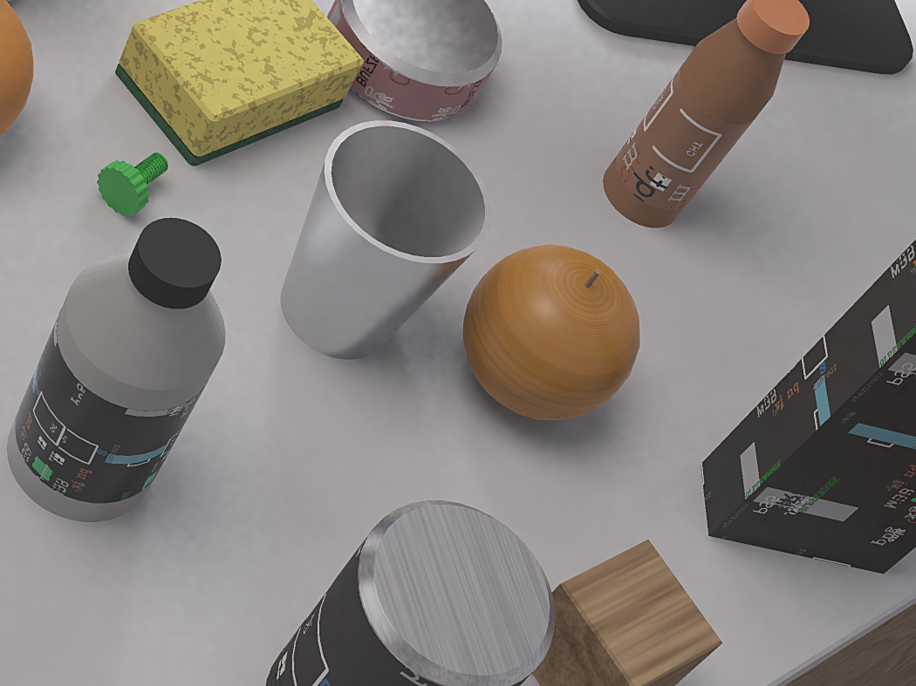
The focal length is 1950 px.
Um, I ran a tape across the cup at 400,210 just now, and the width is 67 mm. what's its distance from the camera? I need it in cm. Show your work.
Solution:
Actual span = 6.7 cm (as stated)
Edges: (305, 219), (456, 269)
Span in pixels = sqrt((456 - 305)^2 + (269 - 219)^2) = 159 px
Distance from the camera = focal length * actual span / span in pixels = 1950 * 6.7 / 159 = 82.2 cm
